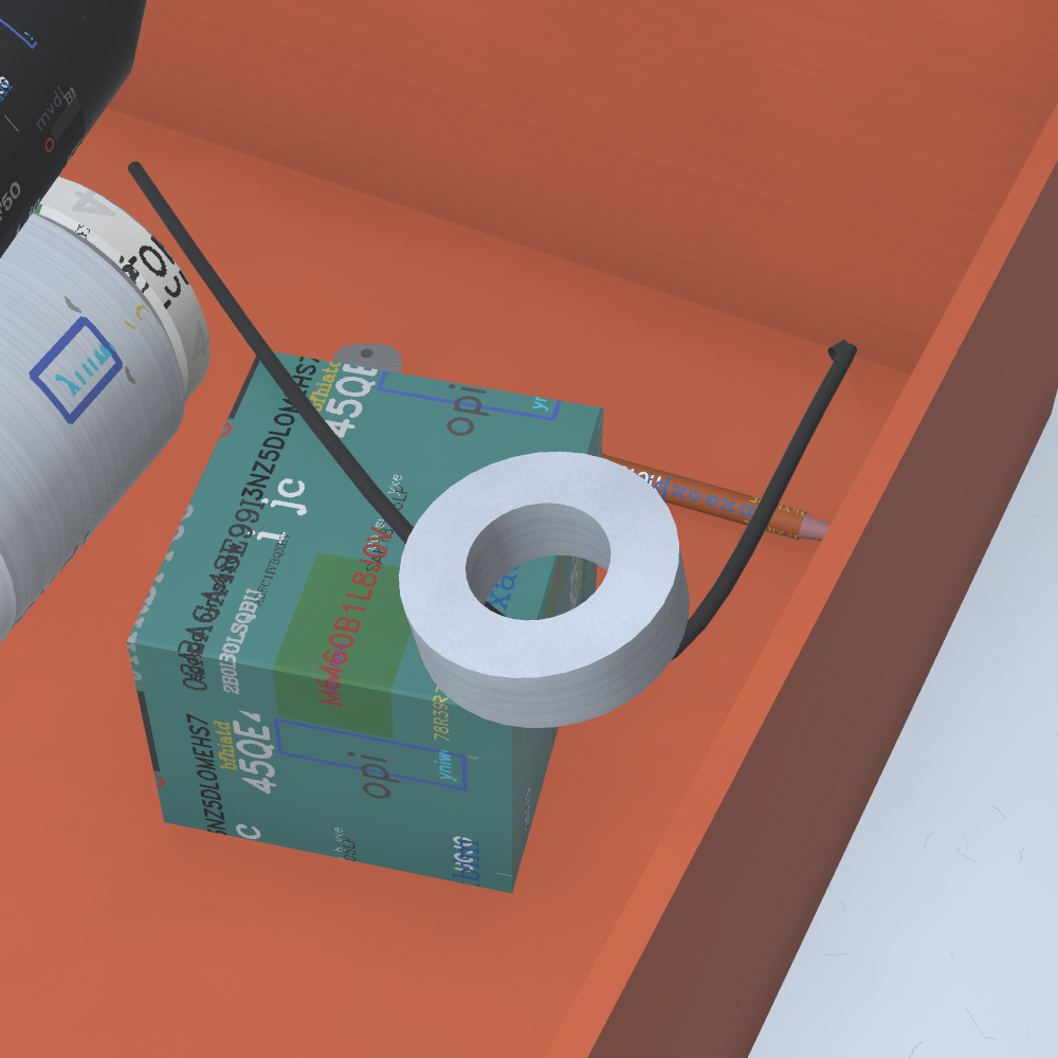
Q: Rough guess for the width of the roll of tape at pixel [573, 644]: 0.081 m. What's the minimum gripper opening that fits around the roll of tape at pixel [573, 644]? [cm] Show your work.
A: Depth ≈ 47.8 cm
Edges: (412, 634), (679, 545)
Size in the image = √((679 − 412)² + (634 − 545)²) = 281 px
Focal length ≈ 2230 px
True size = depth × size in the image / focal length = 47.8 × 281 / 2230 = 6.0 cm
